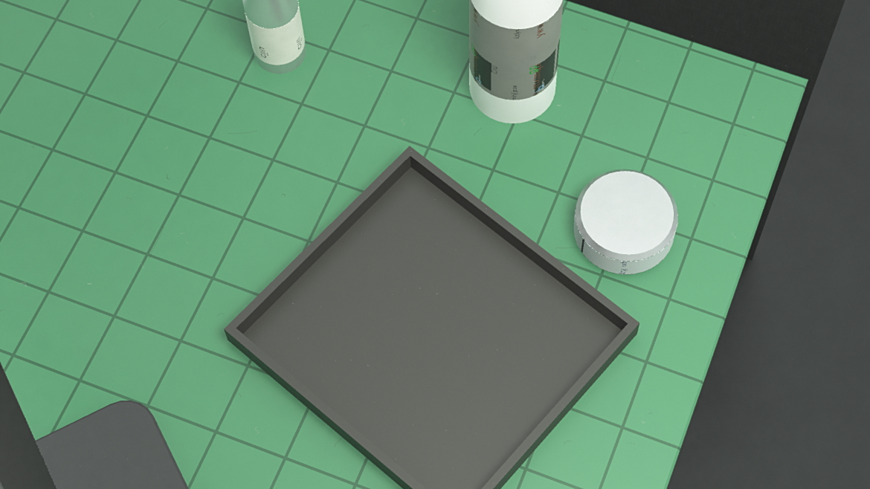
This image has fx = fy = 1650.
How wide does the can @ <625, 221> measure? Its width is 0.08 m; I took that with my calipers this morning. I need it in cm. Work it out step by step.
Physical size = 8.0 cm (given)
No estimate is needed, so the answer is 8.0 cm.
